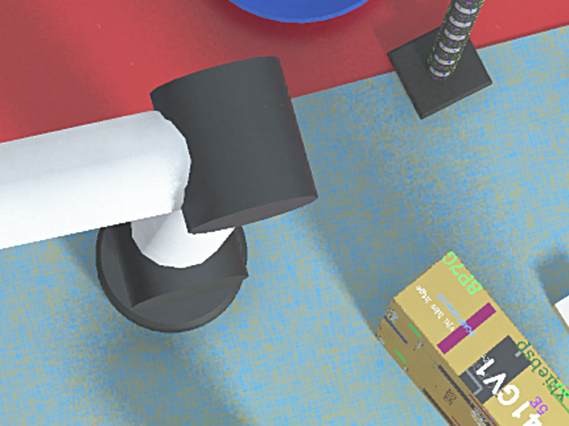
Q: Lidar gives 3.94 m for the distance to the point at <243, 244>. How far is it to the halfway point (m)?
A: Going by the figure you gave, it's 1.97 m.
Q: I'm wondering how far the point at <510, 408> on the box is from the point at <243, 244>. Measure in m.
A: 0.35 m
